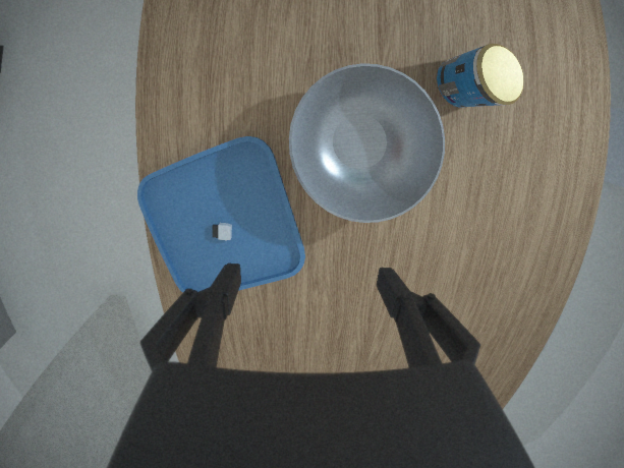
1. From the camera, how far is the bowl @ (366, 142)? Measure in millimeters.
354 millimeters
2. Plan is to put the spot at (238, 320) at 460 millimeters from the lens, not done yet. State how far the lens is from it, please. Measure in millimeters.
453 millimeters
